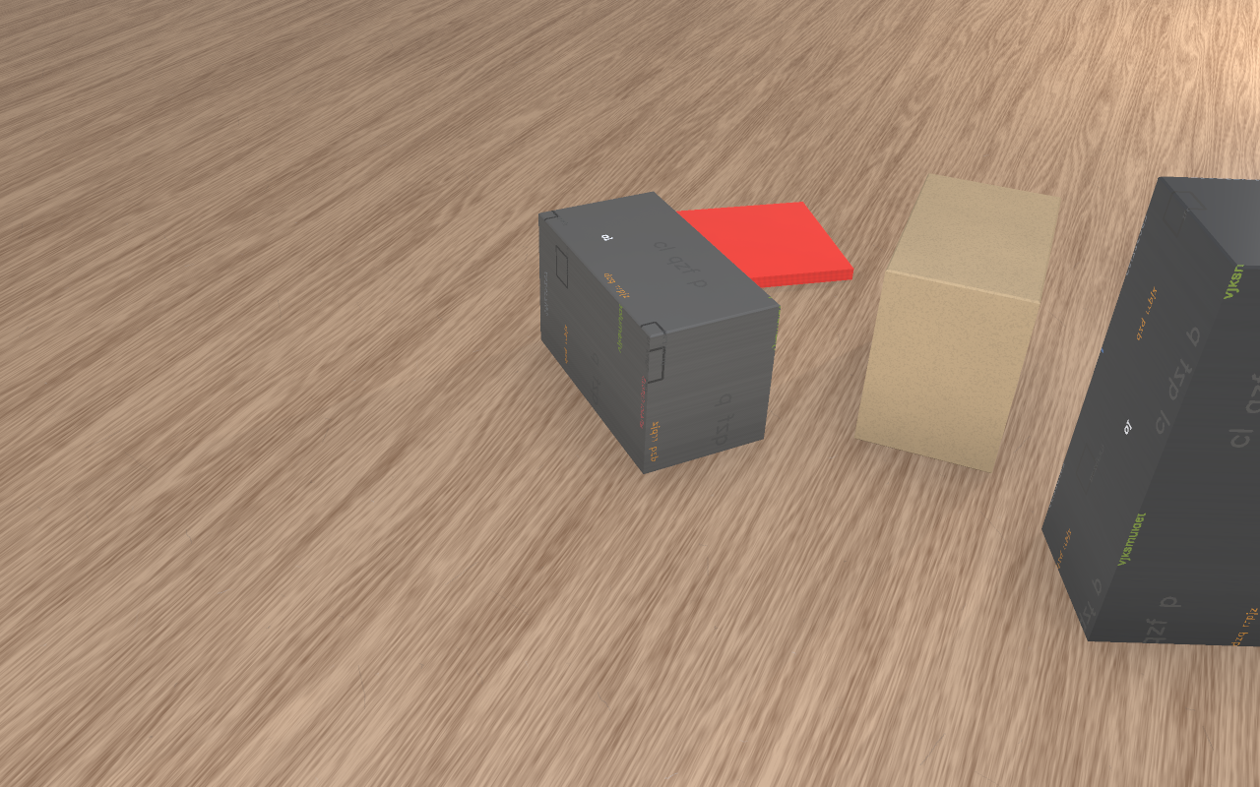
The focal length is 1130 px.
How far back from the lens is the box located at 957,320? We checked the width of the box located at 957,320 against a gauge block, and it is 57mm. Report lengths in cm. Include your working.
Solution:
Actual span = 5.7 cm (your figure)
Endpoints: (880, 299), (1030, 336)
Span in the image = sqrt((1030 - 880)**2 + (336 - 299)**2) = 154 px
Distance from the camera = focal length * actual span / span in the image = 1130 * 5.7 / 154 = 41.8 cm
